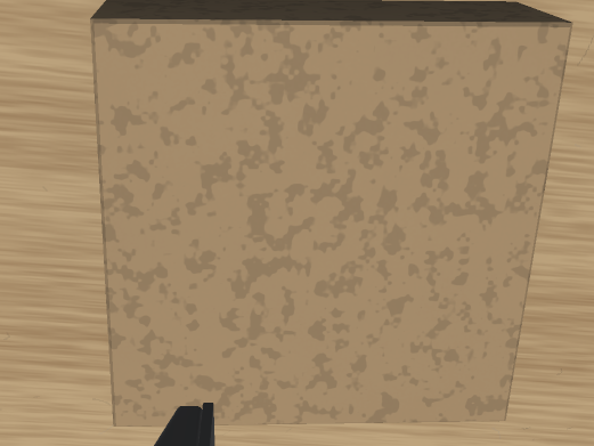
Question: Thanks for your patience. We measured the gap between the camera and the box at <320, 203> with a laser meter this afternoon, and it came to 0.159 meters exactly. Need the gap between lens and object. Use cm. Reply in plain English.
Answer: 15.9 centimeters.

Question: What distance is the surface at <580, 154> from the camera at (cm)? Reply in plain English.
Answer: Depth: 19.5 centimeters.

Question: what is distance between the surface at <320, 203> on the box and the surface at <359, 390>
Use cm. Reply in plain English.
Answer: I get 4.5 centimeters.

